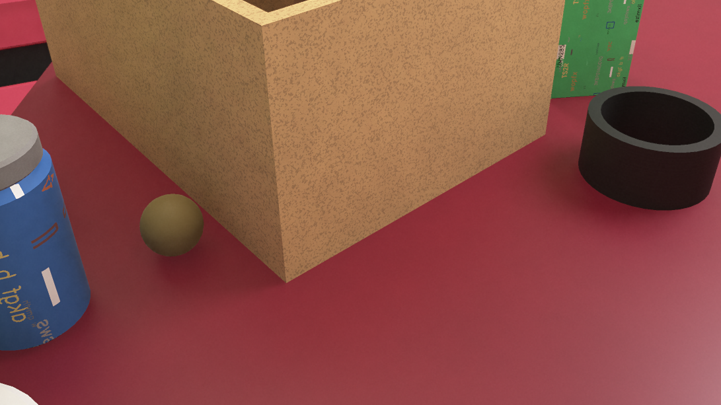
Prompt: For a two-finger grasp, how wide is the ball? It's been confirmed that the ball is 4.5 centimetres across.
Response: 4.5 centimetres.

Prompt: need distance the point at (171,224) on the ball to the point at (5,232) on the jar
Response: 12.2 centimetres.

